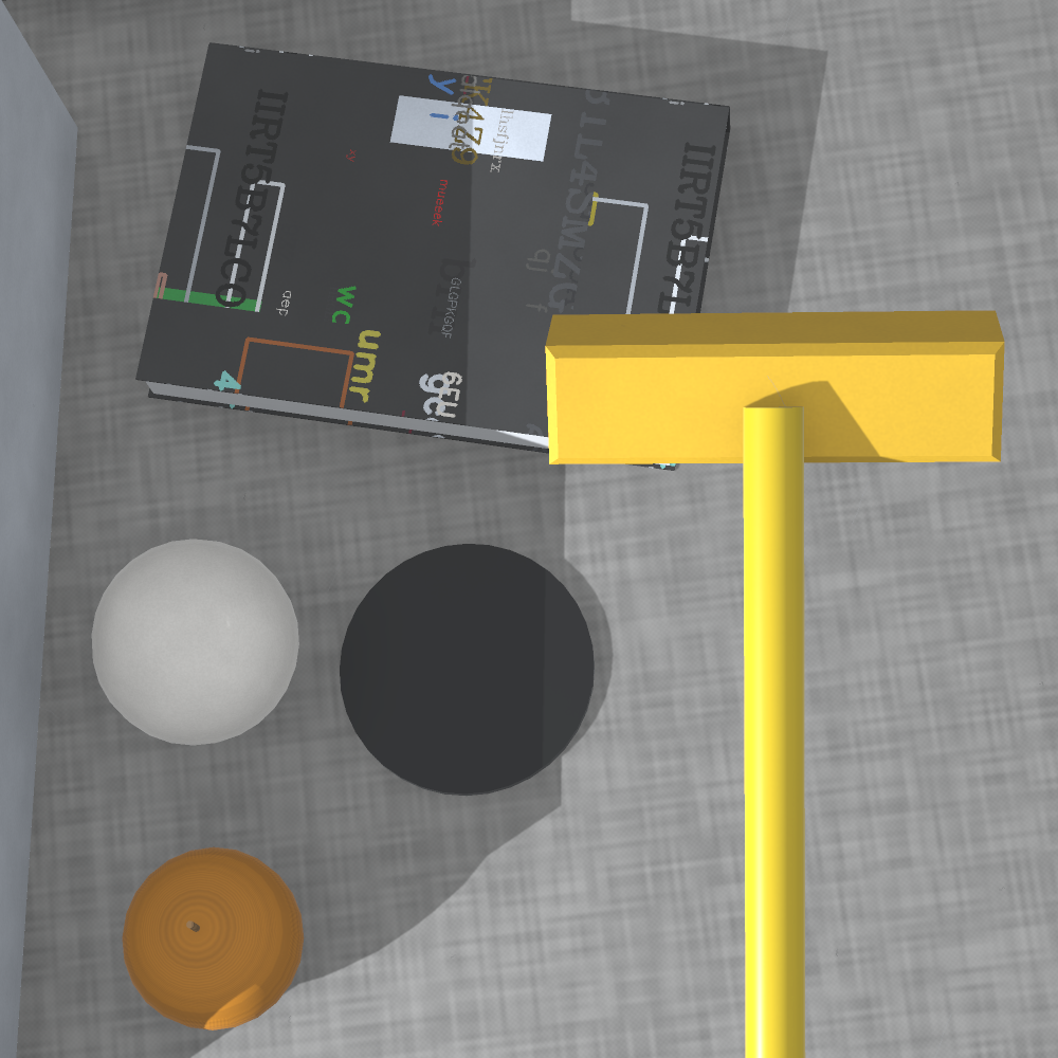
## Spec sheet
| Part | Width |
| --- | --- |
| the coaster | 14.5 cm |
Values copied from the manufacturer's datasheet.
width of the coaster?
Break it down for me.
Actual size = 14.5 cm (your figure)
No estimate is needed, so the answer is 14.5 cm.
